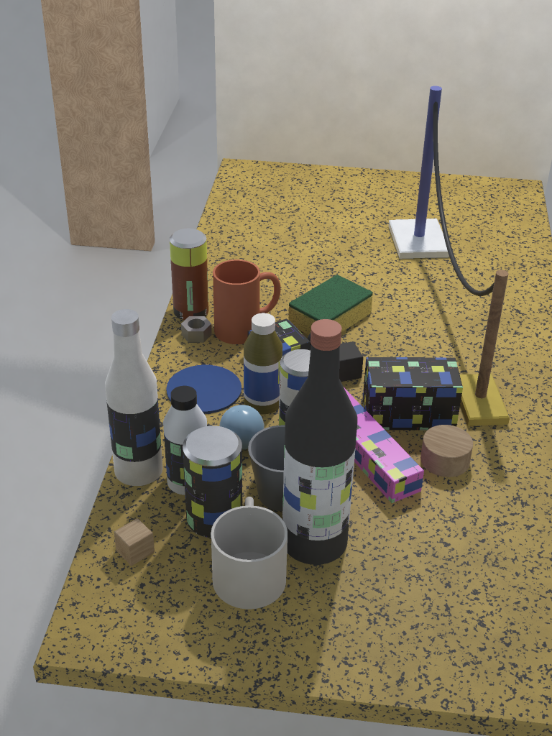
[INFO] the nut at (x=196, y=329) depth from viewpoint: 1.484 m
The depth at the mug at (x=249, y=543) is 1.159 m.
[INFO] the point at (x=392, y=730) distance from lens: 1.9 m
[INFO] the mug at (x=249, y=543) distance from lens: 1.159 m
